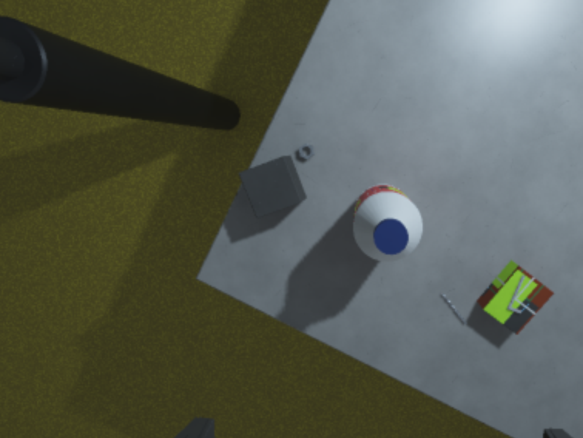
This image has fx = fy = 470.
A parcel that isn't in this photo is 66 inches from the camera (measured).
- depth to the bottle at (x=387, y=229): 15.3 inches.
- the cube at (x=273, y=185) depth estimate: 20.2 inches.
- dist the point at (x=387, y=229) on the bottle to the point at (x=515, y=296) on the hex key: 8.9 inches.
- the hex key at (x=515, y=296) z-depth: 19.9 inches.
